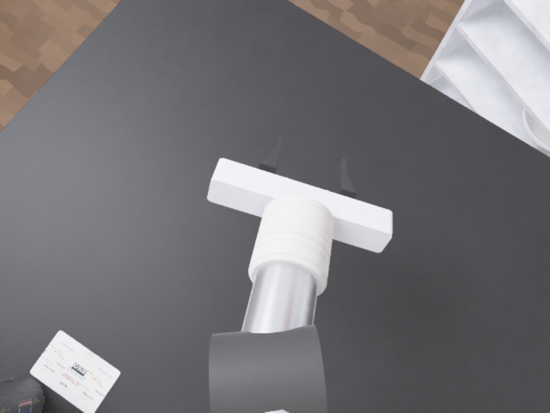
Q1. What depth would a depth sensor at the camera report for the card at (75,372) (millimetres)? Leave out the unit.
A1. 523

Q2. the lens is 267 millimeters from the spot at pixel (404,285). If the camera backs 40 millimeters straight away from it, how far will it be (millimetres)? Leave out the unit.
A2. 307

